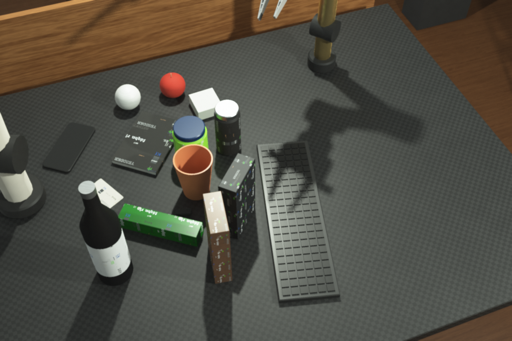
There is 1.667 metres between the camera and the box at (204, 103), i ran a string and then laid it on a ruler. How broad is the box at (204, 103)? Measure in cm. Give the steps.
Distance = 166.7 cm, as given
Edge pixels: (192, 108), (218, 100)
Apparent span = √((218 - 192)² + (108 - 100)²) = 27 px
Focal length ≈ 620 px
True span = distance × apparent span / focal length = 166.7 × 27 / 620 = 7.3 cm
